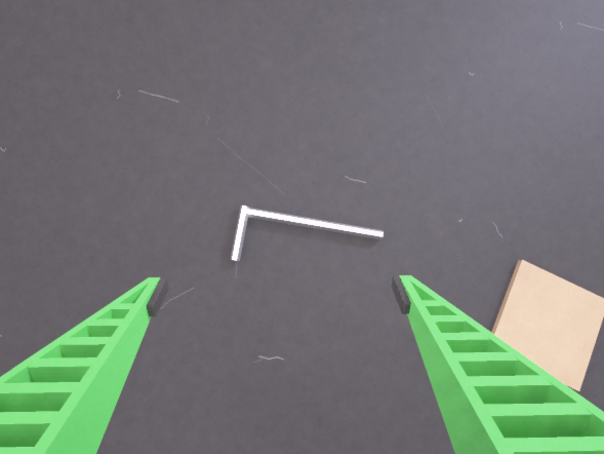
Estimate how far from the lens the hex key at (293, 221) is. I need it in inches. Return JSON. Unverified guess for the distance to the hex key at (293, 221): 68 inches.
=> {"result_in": 8.5}
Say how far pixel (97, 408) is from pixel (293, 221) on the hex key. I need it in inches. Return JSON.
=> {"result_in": 5.6}
